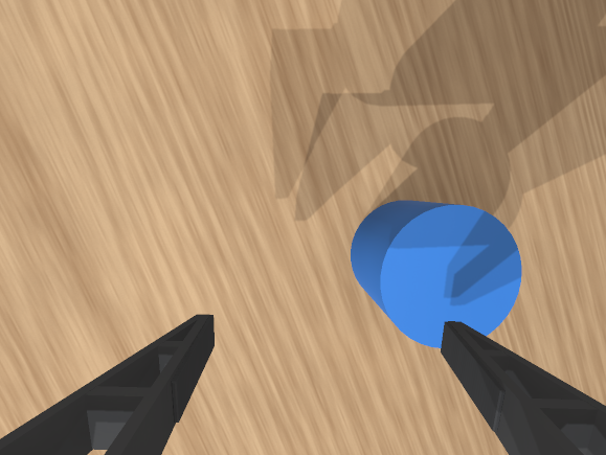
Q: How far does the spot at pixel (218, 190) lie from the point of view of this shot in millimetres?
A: The camera is 182 mm from the spot at pixel (218, 190).
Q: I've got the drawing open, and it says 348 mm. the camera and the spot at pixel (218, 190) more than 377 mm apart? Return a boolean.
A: False
